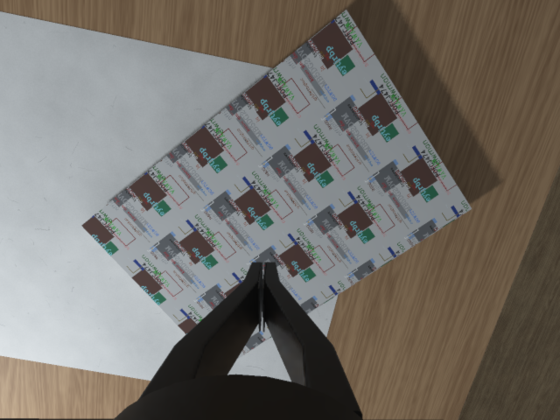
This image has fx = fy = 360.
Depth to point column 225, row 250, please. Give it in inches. It's about 10.2 inches away.
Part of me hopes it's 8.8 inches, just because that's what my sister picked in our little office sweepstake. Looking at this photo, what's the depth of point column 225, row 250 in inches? I'd estimate 10.2 inches.
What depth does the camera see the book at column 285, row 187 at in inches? The depth is 9.6 inches.
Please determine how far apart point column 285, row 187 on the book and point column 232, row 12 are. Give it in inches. It comes to 4.5 inches.
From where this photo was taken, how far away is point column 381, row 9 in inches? 8.8 inches from the camera.
